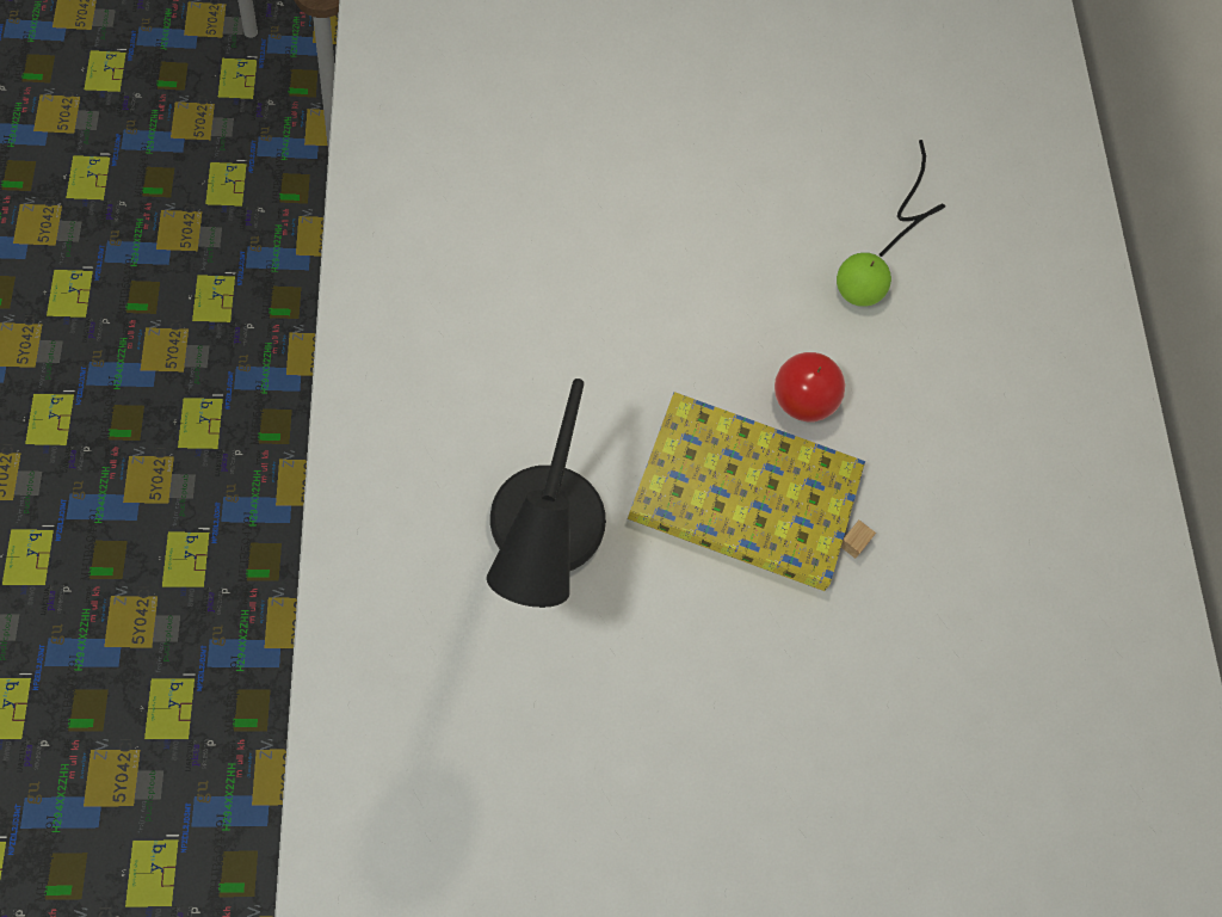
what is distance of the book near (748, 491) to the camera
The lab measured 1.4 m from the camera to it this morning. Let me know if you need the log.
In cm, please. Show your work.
Depth = 140.0 cm (from the question)
So the depth is 140.0 cm.
